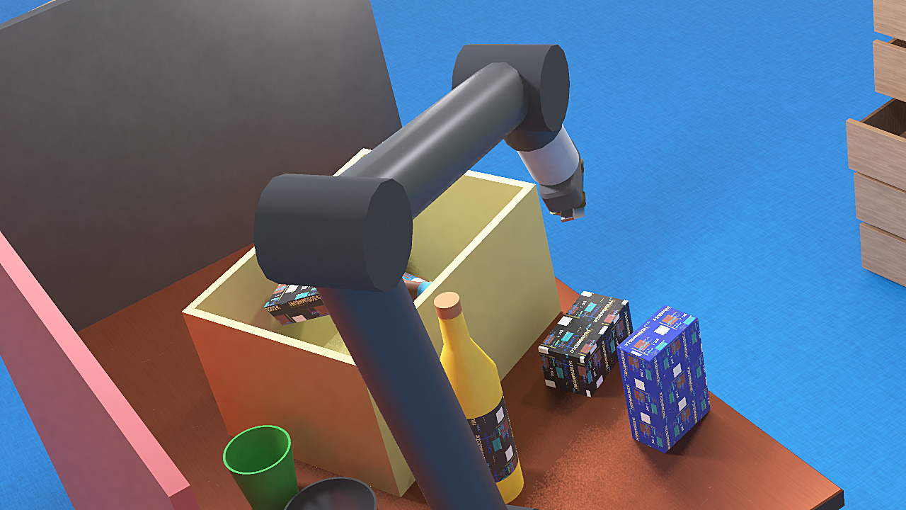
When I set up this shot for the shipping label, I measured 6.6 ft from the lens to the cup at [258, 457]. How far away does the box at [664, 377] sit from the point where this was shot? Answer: 6.2 ft
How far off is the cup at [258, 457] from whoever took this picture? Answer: 6.6 ft
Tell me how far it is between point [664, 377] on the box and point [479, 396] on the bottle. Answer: 0.8 ft
